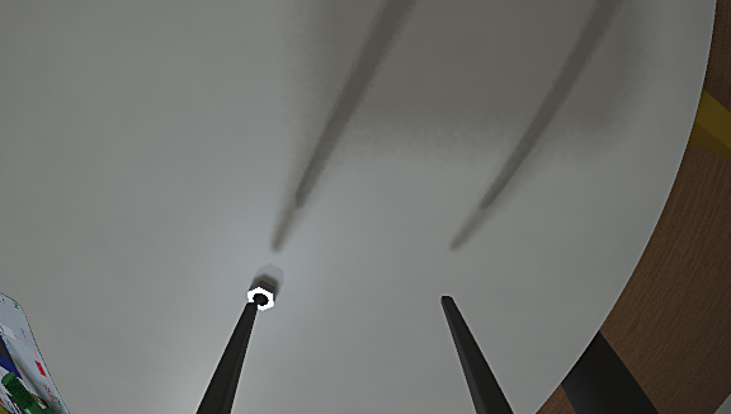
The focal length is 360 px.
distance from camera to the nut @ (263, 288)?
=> Around 173 mm.
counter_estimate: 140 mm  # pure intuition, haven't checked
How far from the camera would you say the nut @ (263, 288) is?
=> Around 173 mm.
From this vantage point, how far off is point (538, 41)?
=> Around 138 mm.
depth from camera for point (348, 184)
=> Around 160 mm.
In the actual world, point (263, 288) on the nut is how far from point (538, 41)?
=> Around 174 mm.
